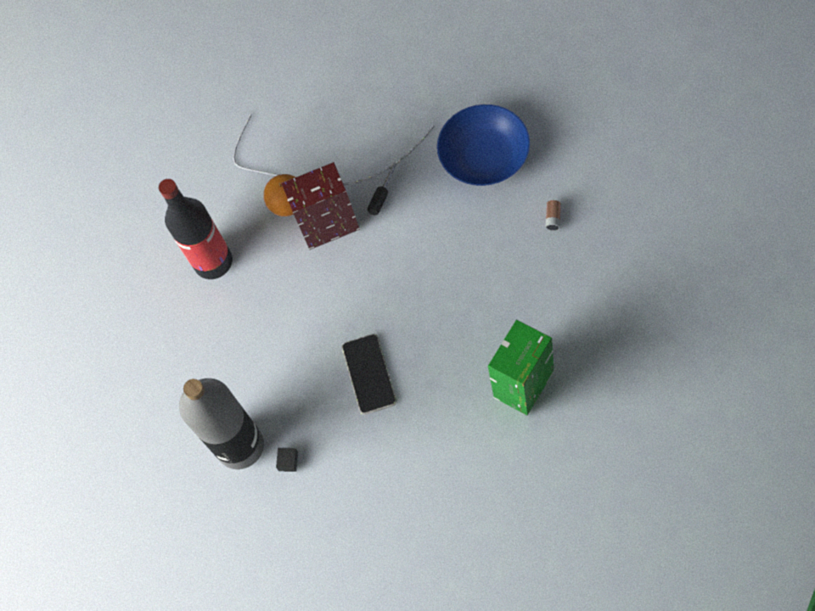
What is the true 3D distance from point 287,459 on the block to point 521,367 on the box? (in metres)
0.45 m
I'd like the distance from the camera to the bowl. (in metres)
2.53 m
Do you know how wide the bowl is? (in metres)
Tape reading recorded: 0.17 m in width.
0.17 m
